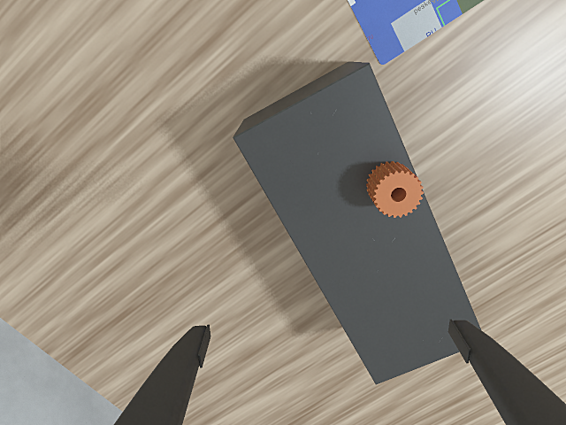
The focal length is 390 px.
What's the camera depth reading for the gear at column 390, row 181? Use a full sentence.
The gear at column 390, row 181 is at a depth of 218 mm.
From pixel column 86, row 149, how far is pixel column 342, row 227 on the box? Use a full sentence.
The vector from pixel column 342, row 227 on the box to pixel column 86, row 149 has a length of 211 mm.
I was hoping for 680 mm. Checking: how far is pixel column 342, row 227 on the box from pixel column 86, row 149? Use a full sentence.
A straight line from pixel column 342, row 227 on the box to pixel column 86, row 149 would be 211 mm long.
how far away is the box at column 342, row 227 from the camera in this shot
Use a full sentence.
The camera is separated from the box at column 342, row 227 by 252 mm.
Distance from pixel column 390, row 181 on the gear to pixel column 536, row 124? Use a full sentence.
The direct distance between pixel column 390, row 181 on the gear and pixel column 536, row 124 works out to 168 mm.
